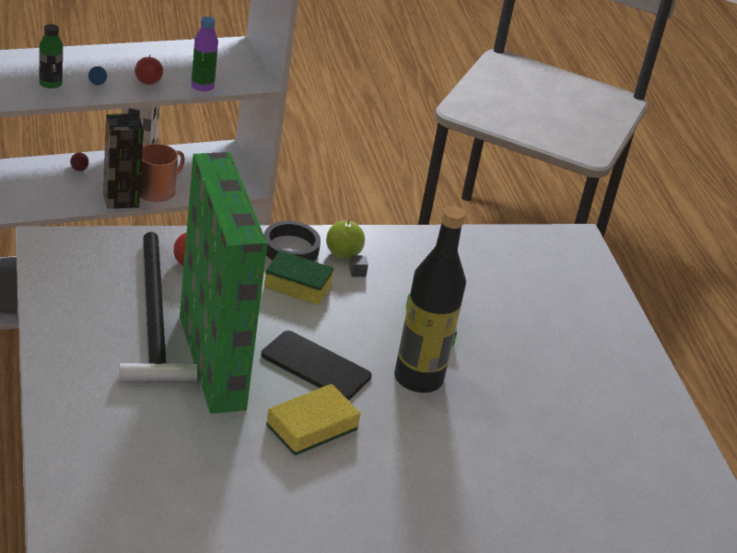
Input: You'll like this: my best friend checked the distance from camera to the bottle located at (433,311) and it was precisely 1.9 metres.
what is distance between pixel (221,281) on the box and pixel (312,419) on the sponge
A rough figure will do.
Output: about 0.2 metres
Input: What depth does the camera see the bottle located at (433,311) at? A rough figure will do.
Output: 1.9 metres
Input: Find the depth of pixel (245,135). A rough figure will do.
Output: about 3.2 metres
